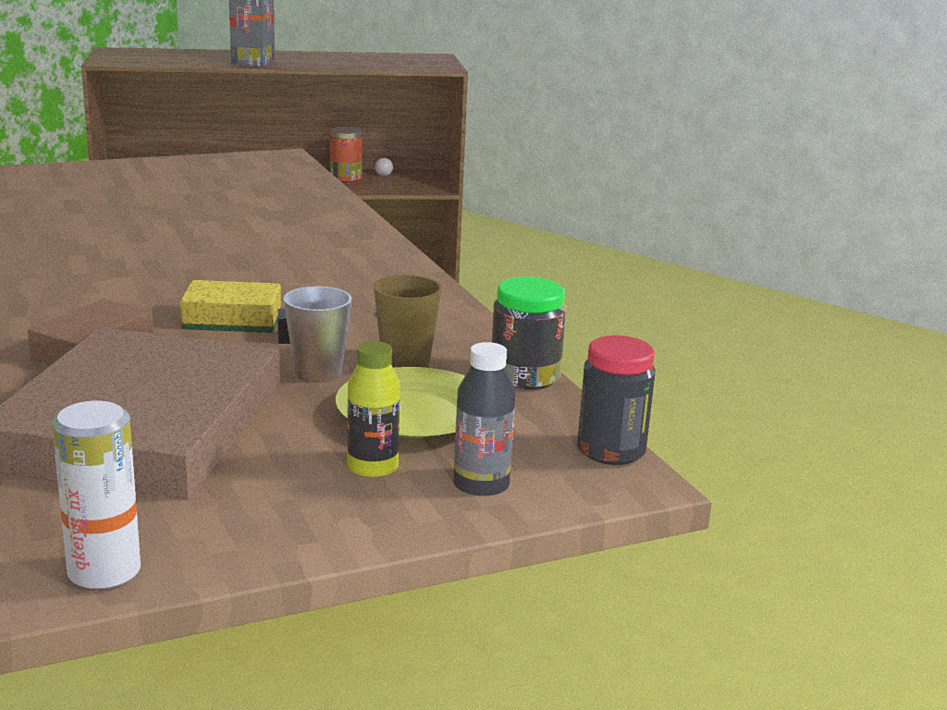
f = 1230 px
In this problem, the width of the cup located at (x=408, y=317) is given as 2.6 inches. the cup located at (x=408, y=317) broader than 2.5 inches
yes
